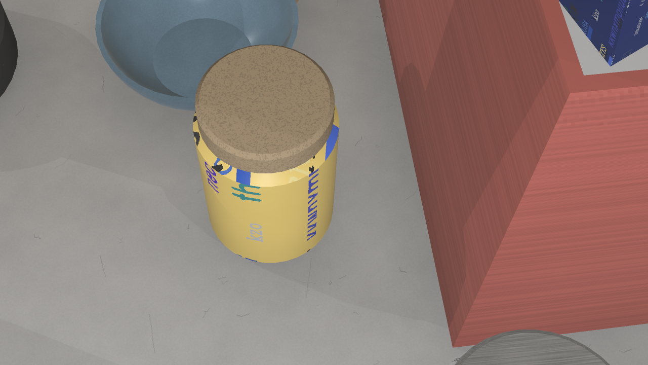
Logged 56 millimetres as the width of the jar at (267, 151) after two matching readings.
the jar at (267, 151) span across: 56 millimetres
